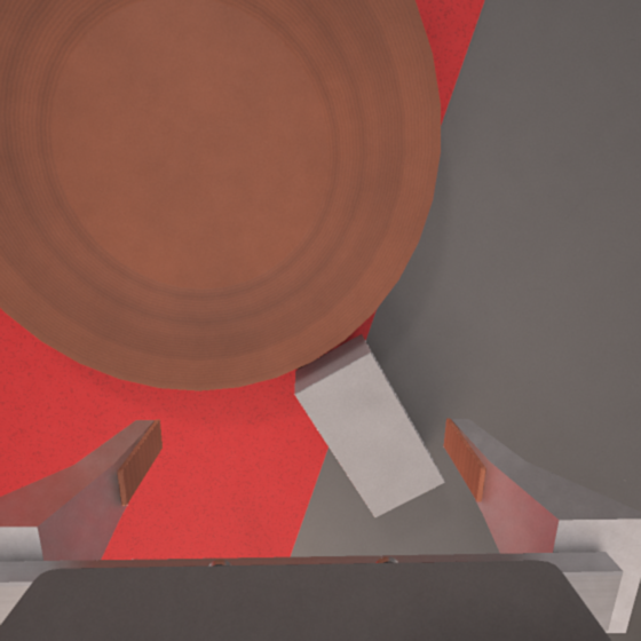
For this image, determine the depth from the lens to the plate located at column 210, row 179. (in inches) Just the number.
6.8
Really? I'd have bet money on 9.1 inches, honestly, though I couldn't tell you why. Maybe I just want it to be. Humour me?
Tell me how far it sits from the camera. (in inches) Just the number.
6.8
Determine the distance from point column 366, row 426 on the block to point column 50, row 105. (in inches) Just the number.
7.6
